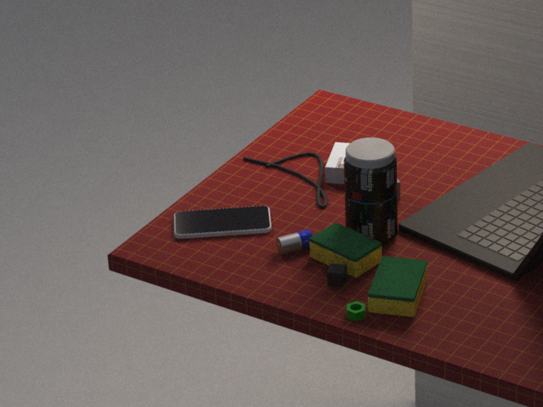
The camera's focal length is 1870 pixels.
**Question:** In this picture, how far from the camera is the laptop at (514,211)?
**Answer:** 279cm, roughly.

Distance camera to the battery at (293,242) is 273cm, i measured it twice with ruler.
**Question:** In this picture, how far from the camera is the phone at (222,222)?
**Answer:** 281cm.

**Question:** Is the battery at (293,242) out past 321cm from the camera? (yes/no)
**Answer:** No

